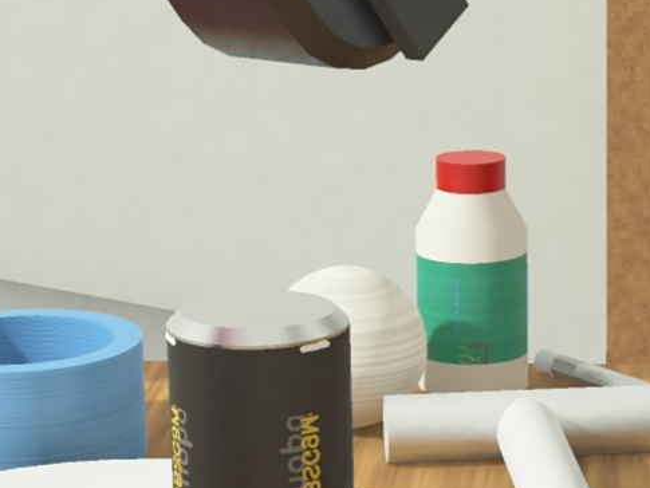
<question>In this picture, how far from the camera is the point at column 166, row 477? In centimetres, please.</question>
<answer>Roughly 104.6 centimetres</answer>
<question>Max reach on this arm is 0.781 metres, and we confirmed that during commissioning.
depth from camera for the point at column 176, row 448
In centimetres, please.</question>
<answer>Roughly 80.4 centimetres</answer>
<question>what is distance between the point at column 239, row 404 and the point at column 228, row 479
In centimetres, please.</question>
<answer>Roughly 2.3 centimetres</answer>
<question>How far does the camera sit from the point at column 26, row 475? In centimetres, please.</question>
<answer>Roughly 104.9 centimetres</answer>
